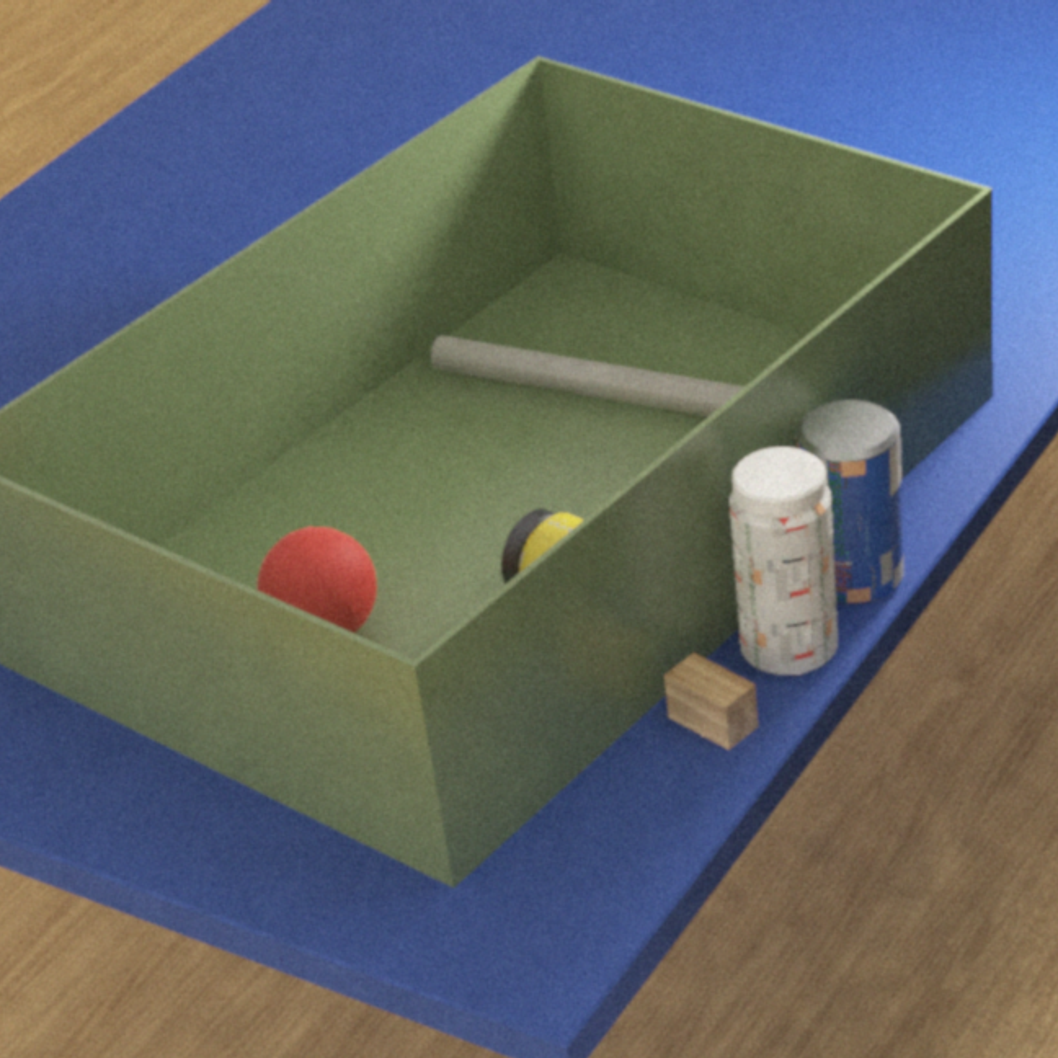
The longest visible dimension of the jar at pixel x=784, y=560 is 15 cm.
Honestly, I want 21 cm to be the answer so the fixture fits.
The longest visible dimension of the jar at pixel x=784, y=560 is 15 cm.
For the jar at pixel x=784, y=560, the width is 6 cm.
